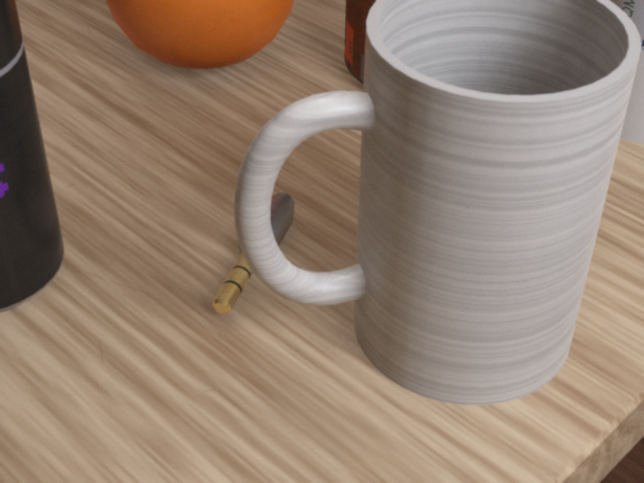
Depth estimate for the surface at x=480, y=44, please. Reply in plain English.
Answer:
The depth of the surface at x=480, y=44 is 302 mm.
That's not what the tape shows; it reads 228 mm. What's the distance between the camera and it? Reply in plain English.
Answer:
Along the camera's viewing axis, the surface at x=480, y=44 is 228 mm out.
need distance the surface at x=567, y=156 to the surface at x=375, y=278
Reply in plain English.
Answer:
Straight-line distance, the surface at x=567, y=156 to the surface at x=375, y=278: 53 mm.
